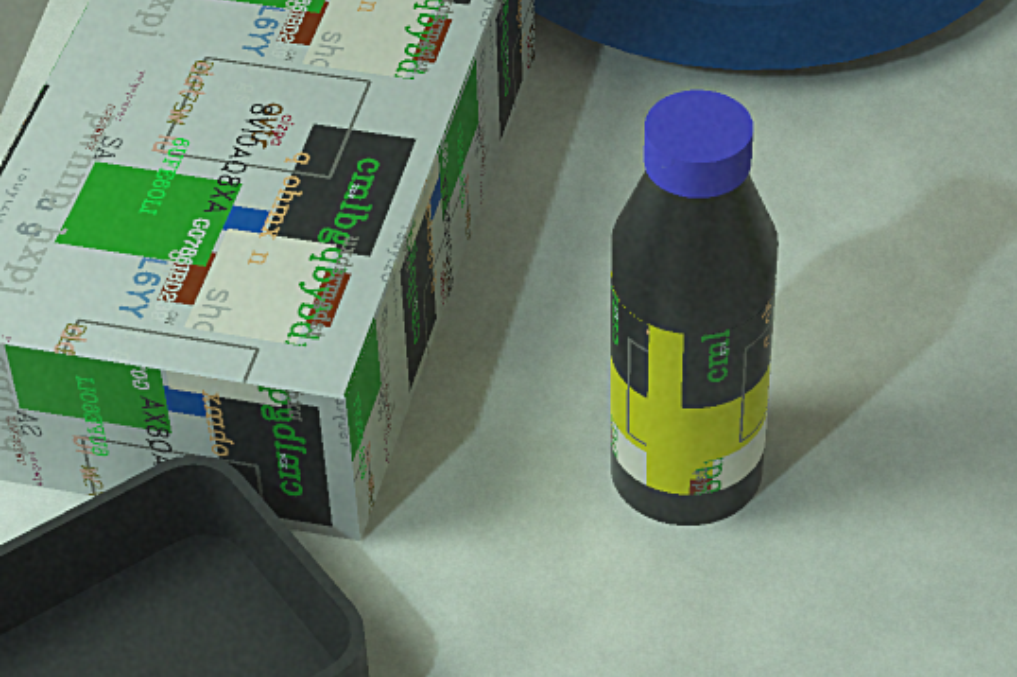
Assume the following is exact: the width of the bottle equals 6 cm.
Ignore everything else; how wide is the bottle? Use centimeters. 6 cm, going by the figure you gave.
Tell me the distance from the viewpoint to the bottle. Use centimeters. 96.3 cm from the camera.
